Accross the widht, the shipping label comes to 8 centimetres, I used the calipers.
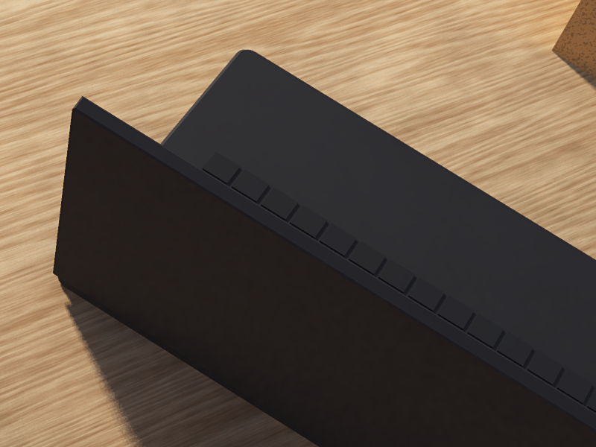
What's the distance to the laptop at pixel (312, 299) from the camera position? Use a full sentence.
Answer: The depth of the laptop at pixel (312, 299) is 94 centimetres.
